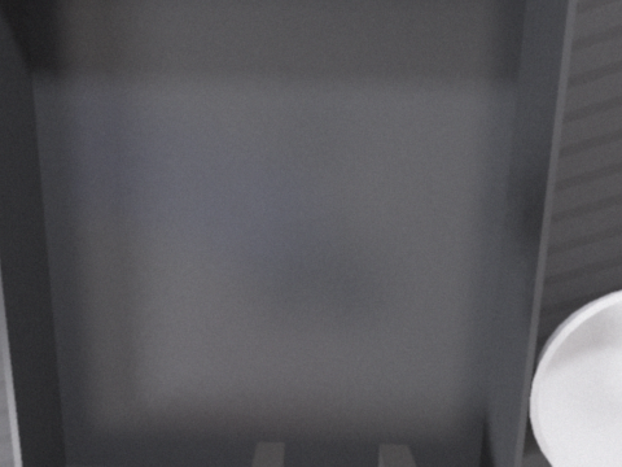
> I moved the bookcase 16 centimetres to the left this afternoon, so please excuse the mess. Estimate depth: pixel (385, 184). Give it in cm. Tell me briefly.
20 centimetres or so.
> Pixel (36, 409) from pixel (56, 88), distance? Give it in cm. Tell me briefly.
Roughly 13.3 centimetres.
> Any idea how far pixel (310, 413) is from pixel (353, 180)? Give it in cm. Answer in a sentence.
It comes to 10.8 centimetres.
